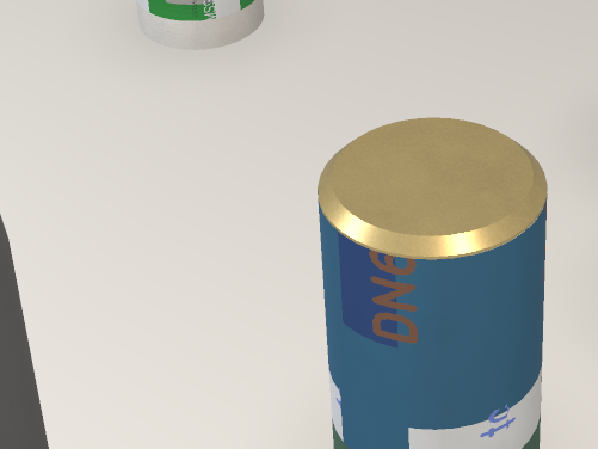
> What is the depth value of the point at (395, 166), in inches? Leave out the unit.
20.3
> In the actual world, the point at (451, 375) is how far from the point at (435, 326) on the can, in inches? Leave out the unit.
0.8
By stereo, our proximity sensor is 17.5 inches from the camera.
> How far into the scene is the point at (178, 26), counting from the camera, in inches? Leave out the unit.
31.5
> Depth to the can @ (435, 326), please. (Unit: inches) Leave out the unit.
19.8
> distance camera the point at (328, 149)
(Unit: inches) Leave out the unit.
29
